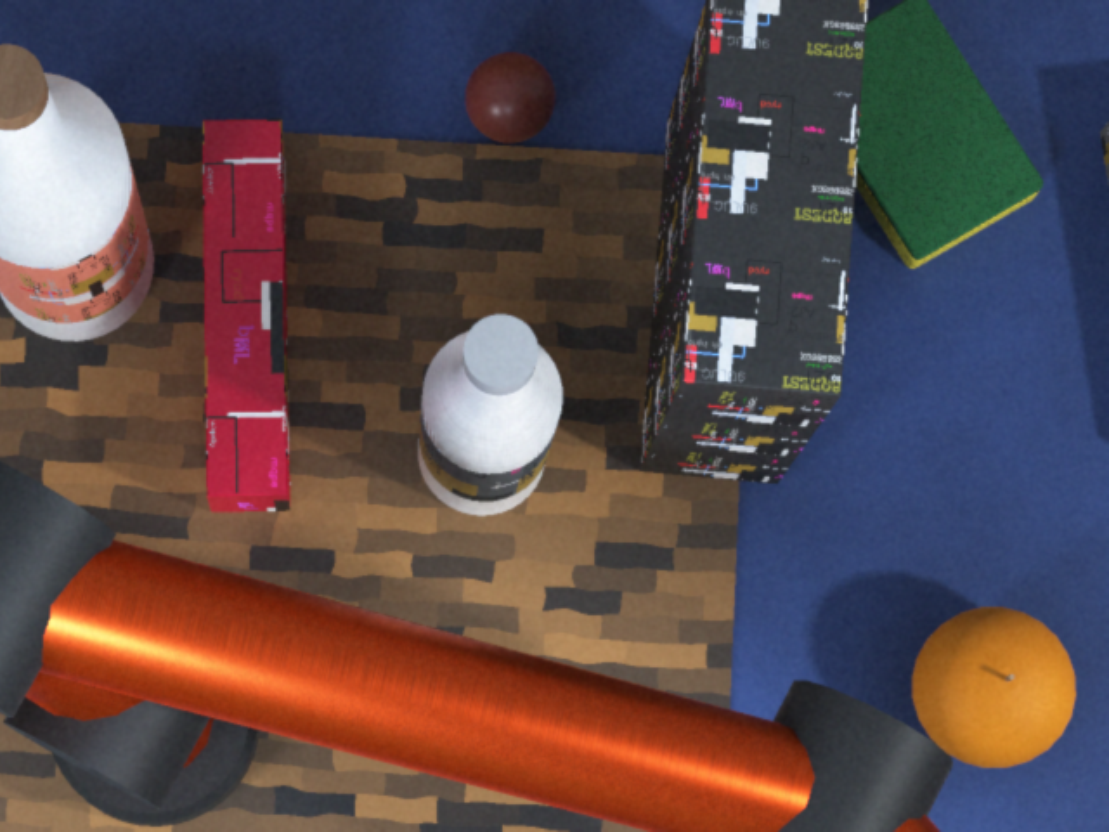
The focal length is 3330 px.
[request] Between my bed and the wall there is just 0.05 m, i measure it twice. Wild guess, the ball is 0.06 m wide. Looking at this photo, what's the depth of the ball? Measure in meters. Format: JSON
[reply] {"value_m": 1.55}
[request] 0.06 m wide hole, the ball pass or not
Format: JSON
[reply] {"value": true}
